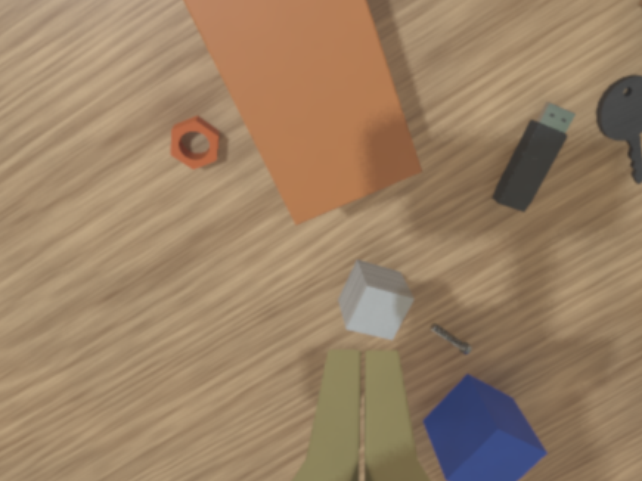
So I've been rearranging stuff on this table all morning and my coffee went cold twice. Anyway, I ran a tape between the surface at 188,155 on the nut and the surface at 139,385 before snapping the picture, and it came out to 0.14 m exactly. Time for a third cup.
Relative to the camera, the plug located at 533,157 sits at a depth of 0.243 m.
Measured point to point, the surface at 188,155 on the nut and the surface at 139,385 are 0.14 m apart.
